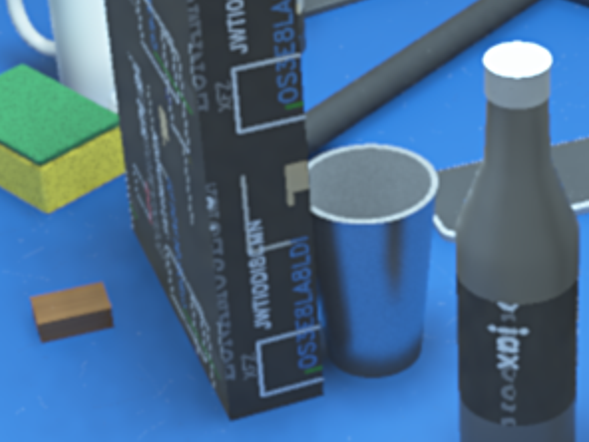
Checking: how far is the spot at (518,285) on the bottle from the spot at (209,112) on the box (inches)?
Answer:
Around 6.6 inches
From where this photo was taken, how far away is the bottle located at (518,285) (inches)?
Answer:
Around 36.3 inches
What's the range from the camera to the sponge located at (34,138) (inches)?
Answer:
Around 48 inches
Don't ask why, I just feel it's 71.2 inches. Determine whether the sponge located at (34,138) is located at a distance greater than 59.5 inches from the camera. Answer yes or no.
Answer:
No
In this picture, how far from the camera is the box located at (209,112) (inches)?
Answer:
Around 37.1 inches
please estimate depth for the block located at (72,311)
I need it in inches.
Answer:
Around 43.9 inches
